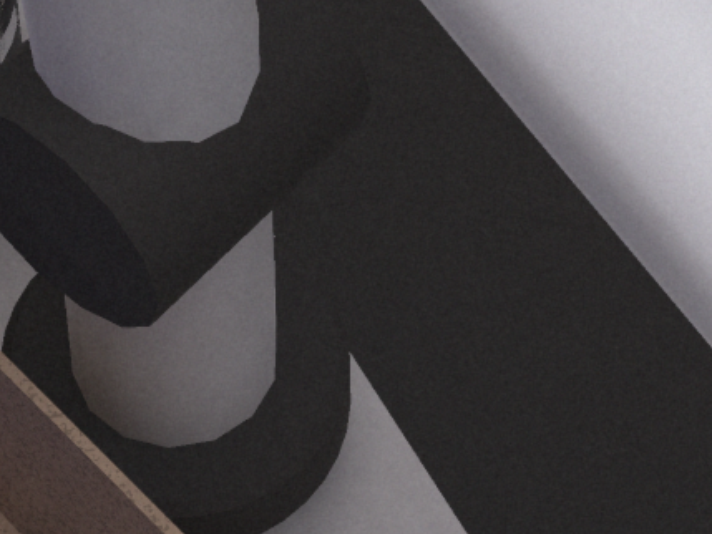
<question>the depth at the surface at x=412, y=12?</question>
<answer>Roughly 2.54 m</answer>
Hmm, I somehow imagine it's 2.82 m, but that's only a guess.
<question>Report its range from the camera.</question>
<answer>Roughly 2.54 m</answer>
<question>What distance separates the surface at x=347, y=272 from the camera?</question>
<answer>Roughly 2.46 m</answer>
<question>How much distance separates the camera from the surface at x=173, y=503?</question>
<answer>Roughly 1.67 m</answer>
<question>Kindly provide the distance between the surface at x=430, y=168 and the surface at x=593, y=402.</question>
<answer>Roughly 0.15 m</answer>
